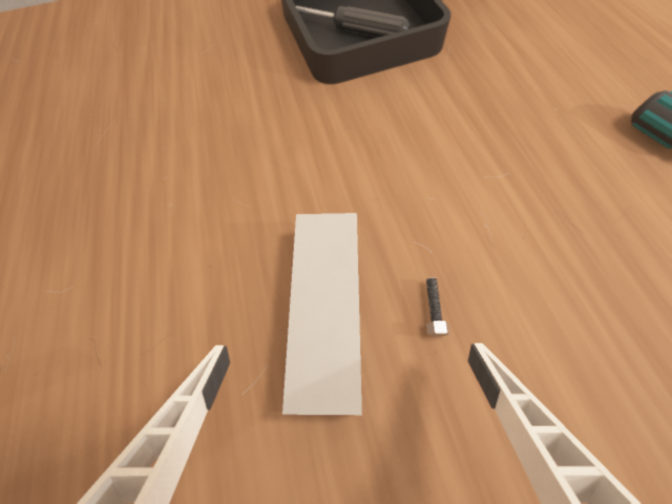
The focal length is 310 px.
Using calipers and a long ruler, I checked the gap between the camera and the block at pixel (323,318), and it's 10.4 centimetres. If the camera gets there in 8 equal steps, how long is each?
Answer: 1.3 centimetres
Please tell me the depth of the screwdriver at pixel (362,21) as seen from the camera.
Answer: 17.9 centimetres
